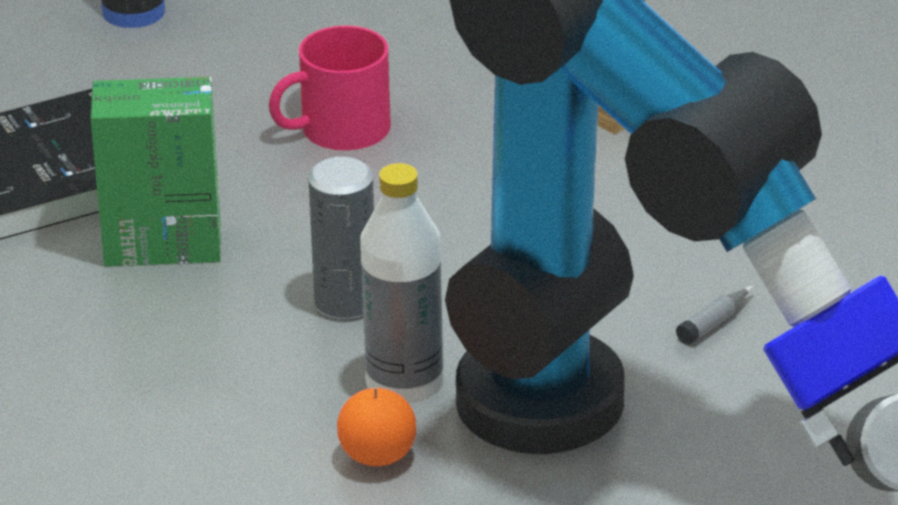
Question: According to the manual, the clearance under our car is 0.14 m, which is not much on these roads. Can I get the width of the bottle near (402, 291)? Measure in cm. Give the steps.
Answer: Distance: about 298.9 cm
Endpoints: (363, 284), (440, 281)
Size in the image = sqrt((440 - 363)^2 + (284 - 281)^2) = 77 px
Focal length: about 3750 px
True size = distance * size in the image / focal length = 298.9 * 77 / 3750 = 6.1 cm
